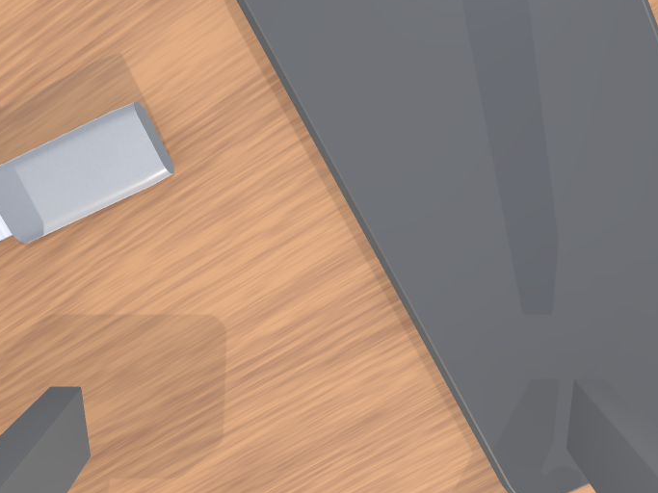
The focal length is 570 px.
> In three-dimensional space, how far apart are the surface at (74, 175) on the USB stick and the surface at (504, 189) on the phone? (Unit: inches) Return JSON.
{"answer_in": 3.8}
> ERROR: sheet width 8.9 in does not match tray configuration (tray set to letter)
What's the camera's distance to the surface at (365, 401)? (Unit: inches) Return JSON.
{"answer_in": 5.9}
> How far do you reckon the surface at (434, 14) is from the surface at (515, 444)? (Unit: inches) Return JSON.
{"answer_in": 4.1}
